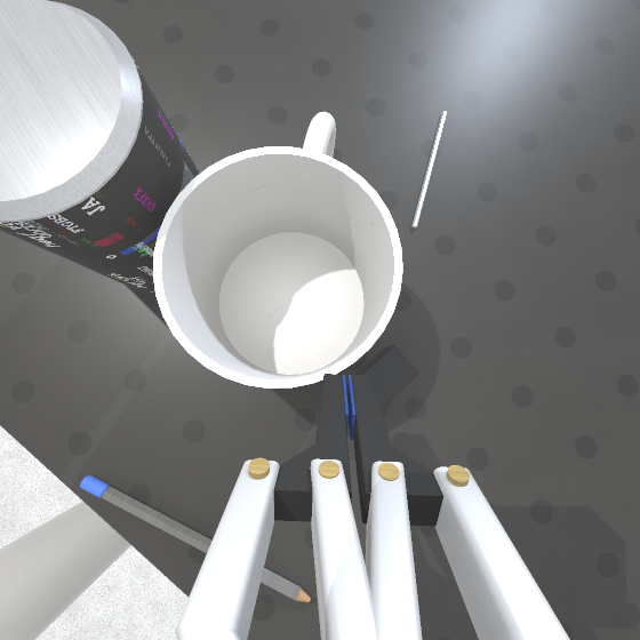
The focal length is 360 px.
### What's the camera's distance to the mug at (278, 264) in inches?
I'd estimate 8.2 in.

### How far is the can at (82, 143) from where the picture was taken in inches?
4.1 in or so.

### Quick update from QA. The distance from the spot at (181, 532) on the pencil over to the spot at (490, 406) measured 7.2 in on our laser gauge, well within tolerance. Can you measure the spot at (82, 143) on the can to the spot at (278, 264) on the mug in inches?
4.6 in

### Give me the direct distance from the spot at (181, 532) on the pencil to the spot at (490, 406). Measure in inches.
The answer is 7.2 in.

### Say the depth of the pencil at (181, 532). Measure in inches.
7.4 in from the camera.

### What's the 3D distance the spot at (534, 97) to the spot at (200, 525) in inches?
It comes to 13 in.

